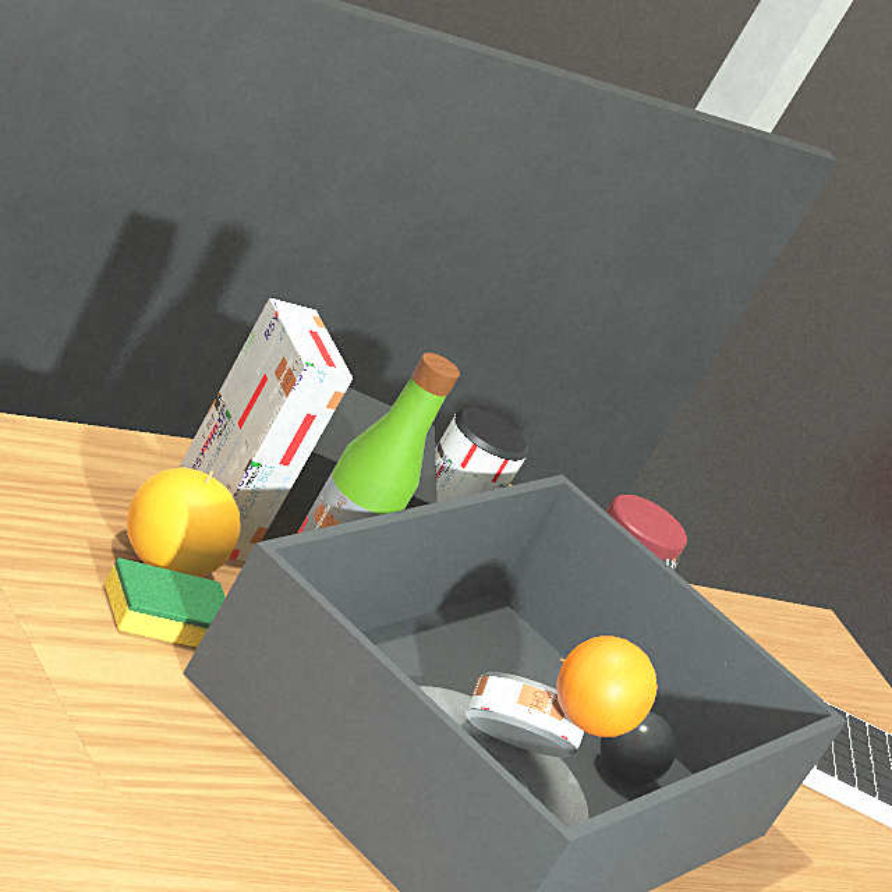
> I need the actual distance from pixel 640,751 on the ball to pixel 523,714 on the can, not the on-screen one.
0.14 meters.
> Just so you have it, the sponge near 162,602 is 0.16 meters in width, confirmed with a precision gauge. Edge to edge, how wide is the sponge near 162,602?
0.16 meters.
